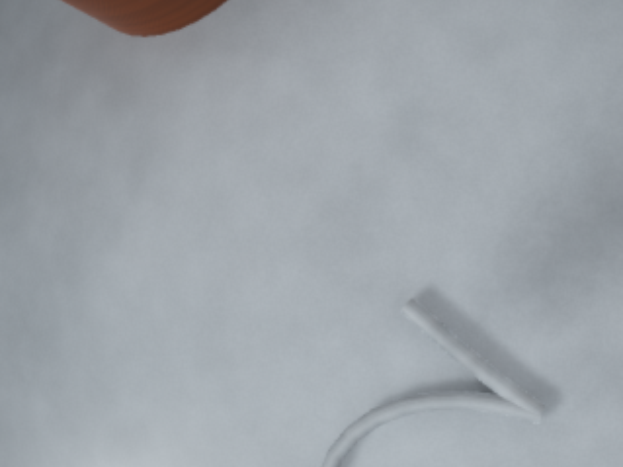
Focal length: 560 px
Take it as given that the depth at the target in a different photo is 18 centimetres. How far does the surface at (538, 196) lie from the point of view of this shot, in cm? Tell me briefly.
I'd estimate 14.4 centimeters.

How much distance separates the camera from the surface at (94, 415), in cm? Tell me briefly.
Roughly 19 centimeters from the viewpoint.

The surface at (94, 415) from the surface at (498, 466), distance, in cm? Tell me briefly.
Roughly 14.4 centimeters.

